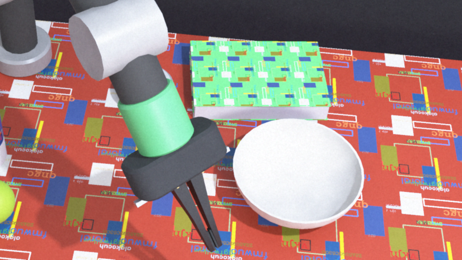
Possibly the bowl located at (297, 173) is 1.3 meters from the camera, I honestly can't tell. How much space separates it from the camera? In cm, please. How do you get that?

Real size ≈ 18.1 cm
Edges: (234, 173), (363, 173)
Apparent size = 363 − 234 = 129 px
Focal length ≈ 830 px
Depth = focal length × real size / apparent size = 830 × 18.1 / 129 = 116.5 cm
